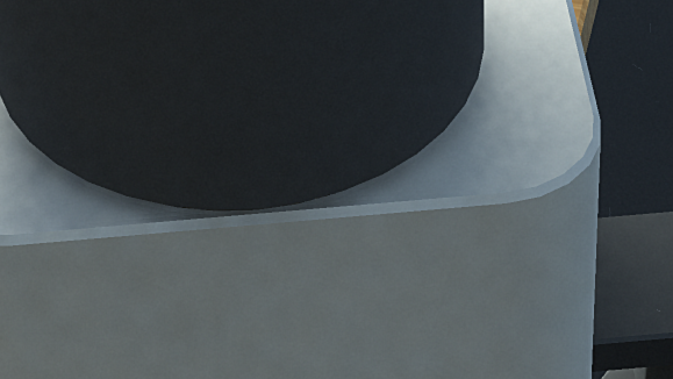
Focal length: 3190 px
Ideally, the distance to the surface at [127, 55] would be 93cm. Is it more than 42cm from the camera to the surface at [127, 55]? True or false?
False

